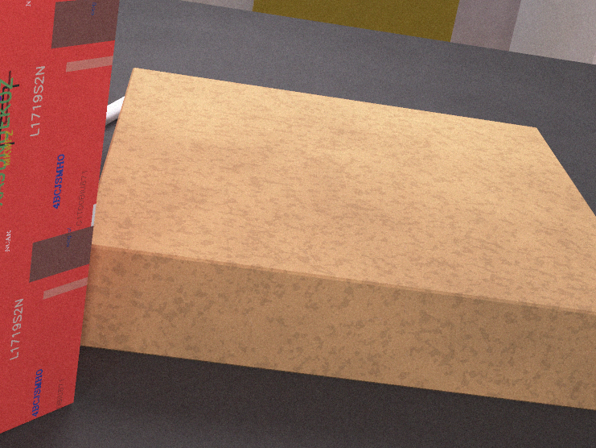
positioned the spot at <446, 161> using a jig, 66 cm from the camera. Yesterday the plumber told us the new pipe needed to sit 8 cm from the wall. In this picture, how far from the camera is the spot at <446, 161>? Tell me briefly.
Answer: The stated value is 66 cm.
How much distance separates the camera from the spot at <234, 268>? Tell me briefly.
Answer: Depth: 50 cm.
